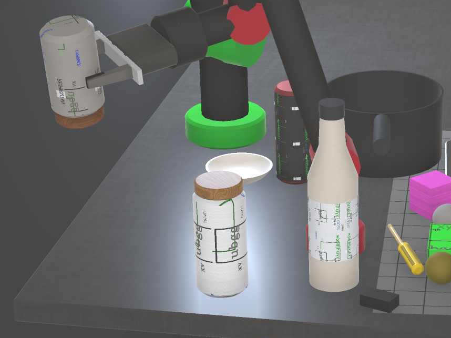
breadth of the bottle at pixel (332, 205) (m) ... 0.06
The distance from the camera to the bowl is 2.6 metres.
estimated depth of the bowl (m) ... 2.6
